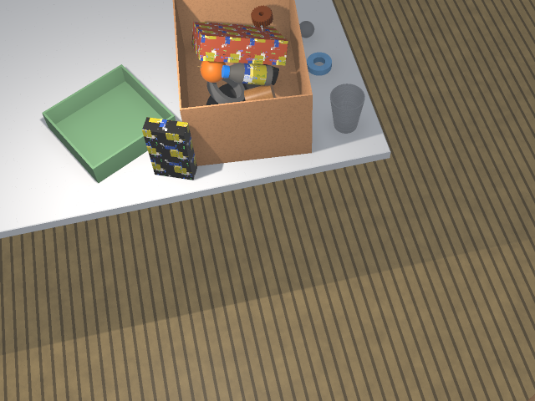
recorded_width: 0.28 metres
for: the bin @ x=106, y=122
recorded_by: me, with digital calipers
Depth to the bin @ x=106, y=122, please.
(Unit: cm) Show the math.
Real size = 28.0 cm (as stated)
Edges: (68, 149), (151, 93)
Size in the image = sqrt((151 - 68)^2 + (149 - 93)^2) = 100 px
Focal length: about 770 px
Distance = focal length * real size / size in the image = 770 * 28.0 / 100 = 215.6 cm
